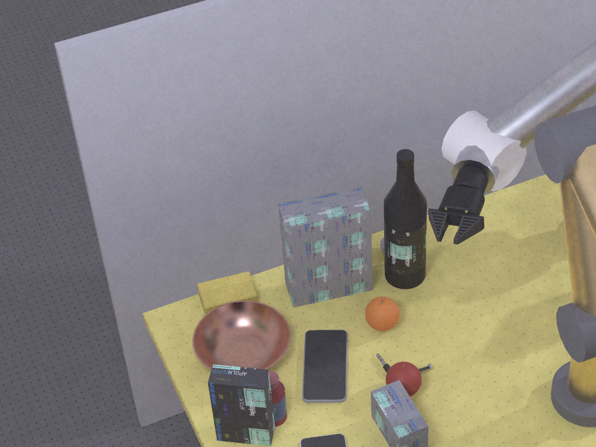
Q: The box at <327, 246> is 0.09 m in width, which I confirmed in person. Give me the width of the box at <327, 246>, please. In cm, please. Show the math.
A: Physical size ≈ 9.0 cm (your figure)
There's nothing to calculate: the width is 9.0 cm.
